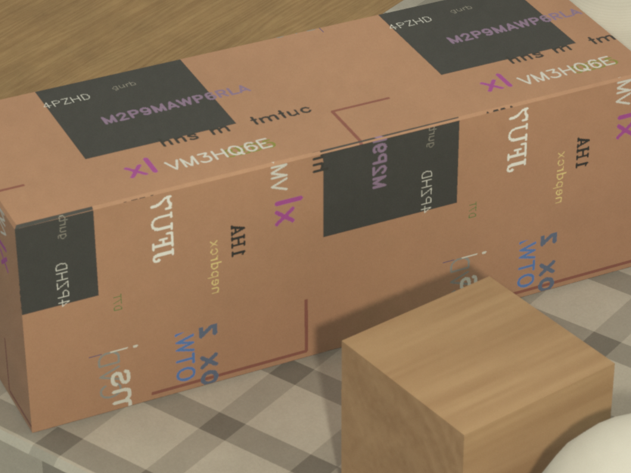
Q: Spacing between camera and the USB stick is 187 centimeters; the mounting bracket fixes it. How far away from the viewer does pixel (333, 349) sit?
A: 73.3 centimeters
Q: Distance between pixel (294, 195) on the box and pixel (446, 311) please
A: 6.5 centimeters
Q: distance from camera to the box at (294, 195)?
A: 69.6 centimeters
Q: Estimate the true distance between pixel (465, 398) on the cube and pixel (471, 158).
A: 11.3 centimeters
